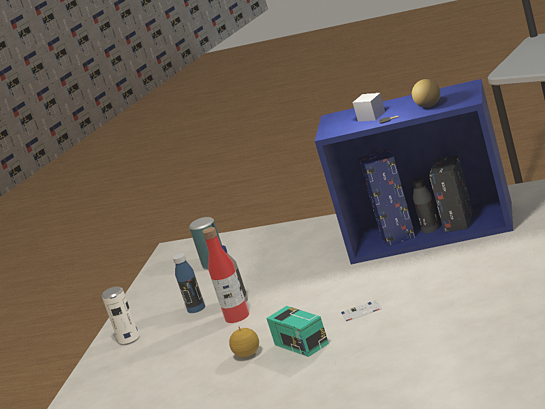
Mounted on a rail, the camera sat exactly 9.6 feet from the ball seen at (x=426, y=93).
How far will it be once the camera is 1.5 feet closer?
Going by the figure you gave, it's 8.1 feet.
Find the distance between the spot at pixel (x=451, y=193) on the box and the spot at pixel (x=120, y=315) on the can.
2.4 feet
